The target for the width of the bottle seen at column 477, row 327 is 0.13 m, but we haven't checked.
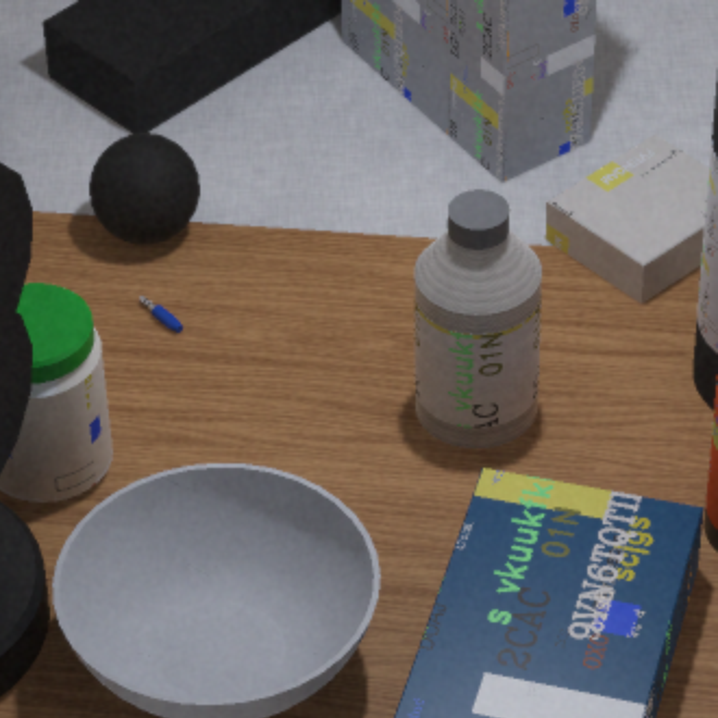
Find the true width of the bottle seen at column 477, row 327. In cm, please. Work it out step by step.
Distance ≈ 150.6 cm
Opposite edges: (414, 318), (540, 318)
Size in pixels = 540 - 414 = 126 px
Focal length ≈ 3020 px
Physical size = distance · size in pixels / focal length = 150.6 · 126 / 3020 = 6.3 cm
